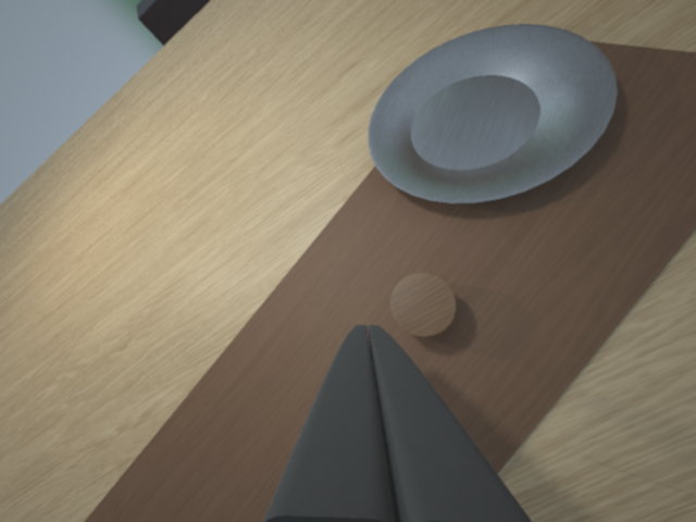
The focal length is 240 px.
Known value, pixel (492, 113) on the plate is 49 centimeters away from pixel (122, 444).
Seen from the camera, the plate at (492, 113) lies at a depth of 21 centimeters.
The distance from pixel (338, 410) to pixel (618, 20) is 36 centimeters.
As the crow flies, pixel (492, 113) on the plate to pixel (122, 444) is 49 centimeters.
